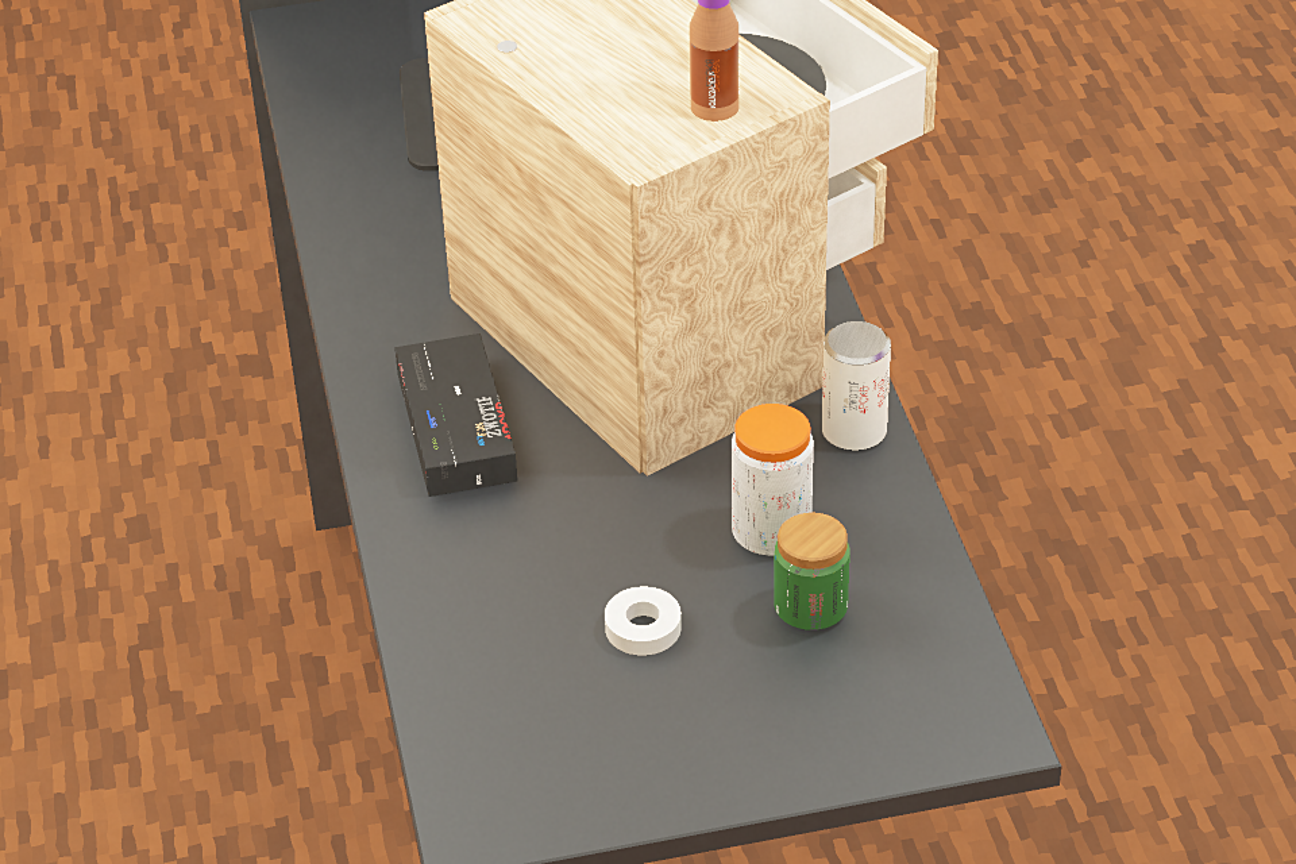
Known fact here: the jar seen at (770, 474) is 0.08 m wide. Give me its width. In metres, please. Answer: 0.08 m
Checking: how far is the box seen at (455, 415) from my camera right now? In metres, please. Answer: 2.94 m
